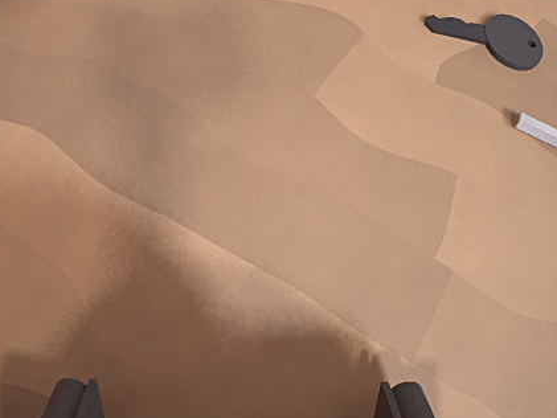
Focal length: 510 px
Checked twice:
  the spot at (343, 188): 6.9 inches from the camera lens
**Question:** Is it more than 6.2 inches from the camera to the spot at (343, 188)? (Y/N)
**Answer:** Y

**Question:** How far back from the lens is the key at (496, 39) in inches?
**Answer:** 7.9 inches

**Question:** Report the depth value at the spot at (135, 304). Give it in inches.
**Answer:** 6.2 inches

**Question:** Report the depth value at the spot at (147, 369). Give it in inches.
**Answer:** 5.9 inches

